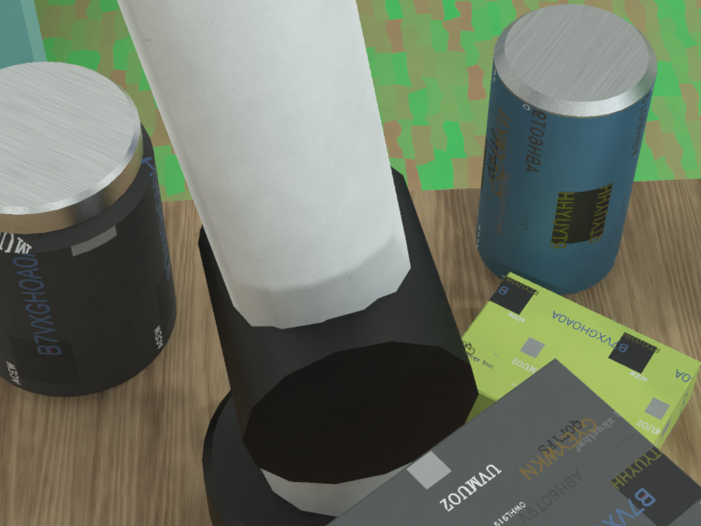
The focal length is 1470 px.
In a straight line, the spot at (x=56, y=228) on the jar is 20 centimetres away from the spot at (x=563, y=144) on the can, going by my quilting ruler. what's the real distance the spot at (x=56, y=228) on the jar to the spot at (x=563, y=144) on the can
20 centimetres
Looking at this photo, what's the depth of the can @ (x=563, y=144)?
58.3 centimetres from the camera.
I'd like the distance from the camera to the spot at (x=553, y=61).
Depth: 58.5 centimetres.
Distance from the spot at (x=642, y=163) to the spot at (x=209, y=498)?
152.1 centimetres
